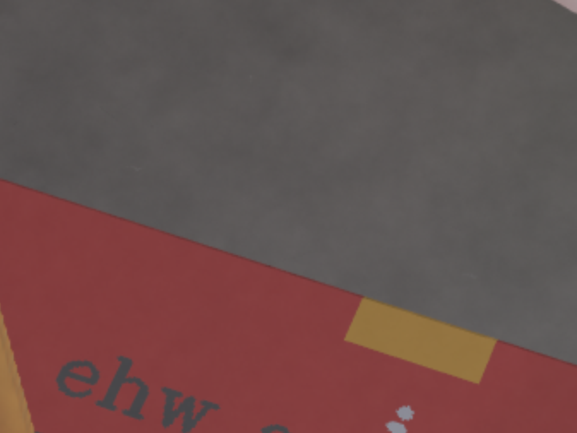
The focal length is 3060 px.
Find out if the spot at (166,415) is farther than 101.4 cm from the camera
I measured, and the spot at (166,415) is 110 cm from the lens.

Yes

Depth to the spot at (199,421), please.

109.8 cm

